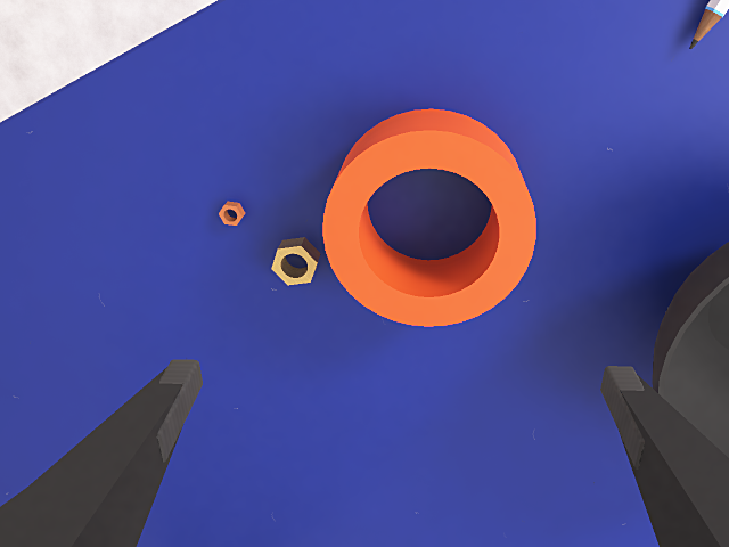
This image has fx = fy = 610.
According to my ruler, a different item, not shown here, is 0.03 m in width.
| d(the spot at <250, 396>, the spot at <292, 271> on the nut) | 0.12 m |
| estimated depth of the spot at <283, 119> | 0.35 m |
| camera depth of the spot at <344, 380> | 0.44 m |
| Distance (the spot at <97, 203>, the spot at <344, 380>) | 0.2 m |
